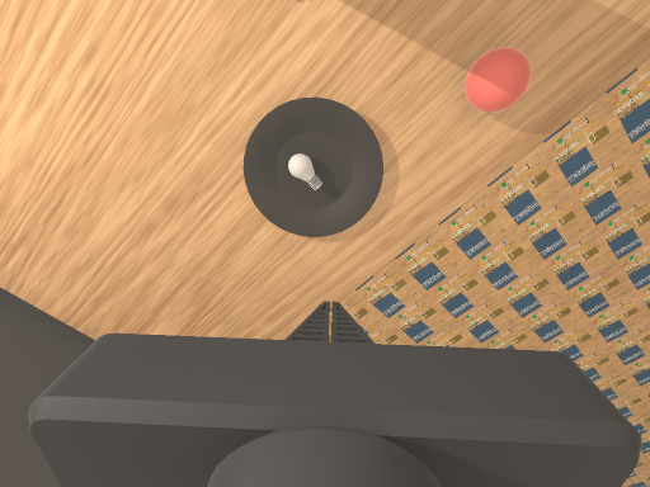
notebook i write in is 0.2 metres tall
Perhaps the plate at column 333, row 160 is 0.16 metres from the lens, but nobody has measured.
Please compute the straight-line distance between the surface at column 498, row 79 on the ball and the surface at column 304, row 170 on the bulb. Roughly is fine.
0.24 metres

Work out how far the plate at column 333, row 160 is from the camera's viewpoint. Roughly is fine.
0.42 metres

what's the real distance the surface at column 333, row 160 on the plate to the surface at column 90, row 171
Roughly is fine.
0.34 metres

